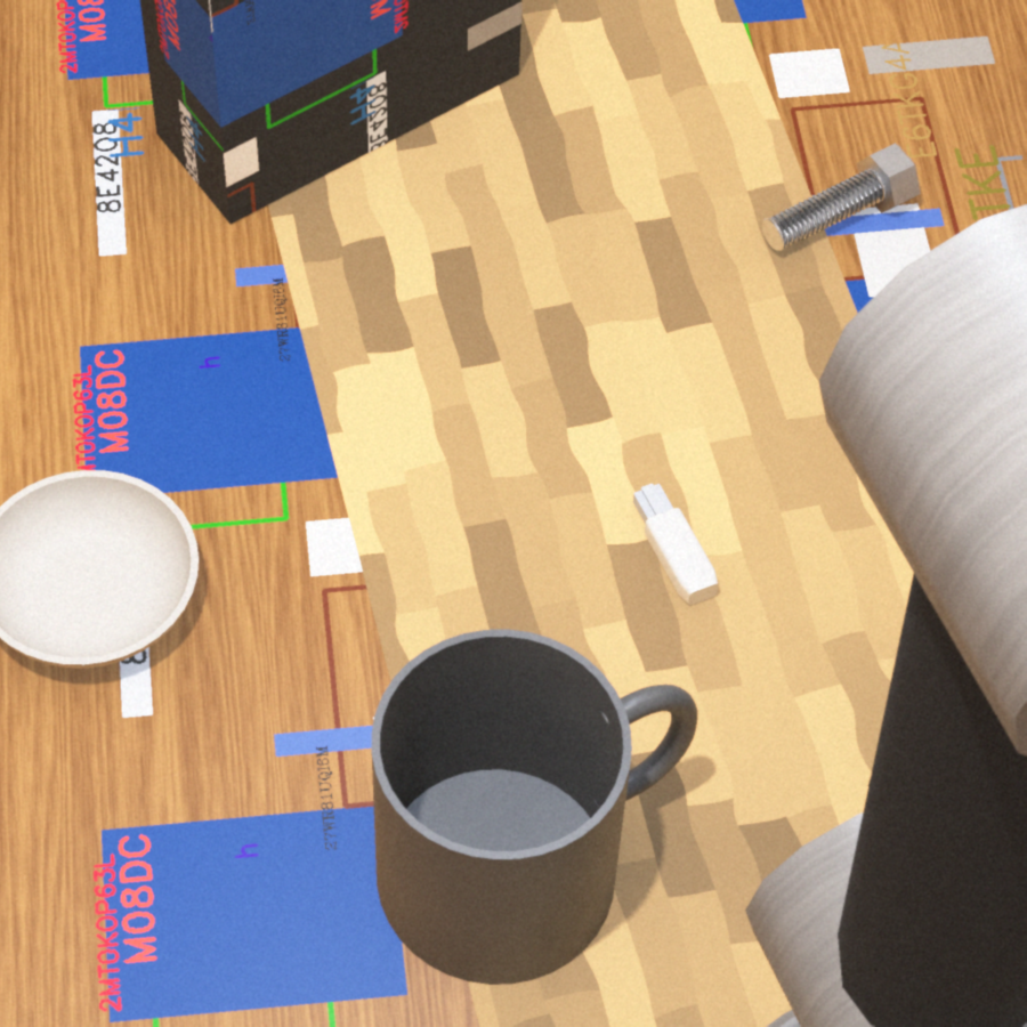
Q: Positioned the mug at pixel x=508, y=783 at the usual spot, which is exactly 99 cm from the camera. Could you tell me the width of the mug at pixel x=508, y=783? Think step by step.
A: Distance from the camera = 99.0 cm, as given
Opposite edges: (371, 737), (617, 856)
Apparent span = √((617 − 371)² + (856 − 737)²) = 273 px
Focal length ≈ 2790 px
Physical span = distance from the camera × apparent span / focal length = 99.0 × 273 / 2790 = 9.7 cm
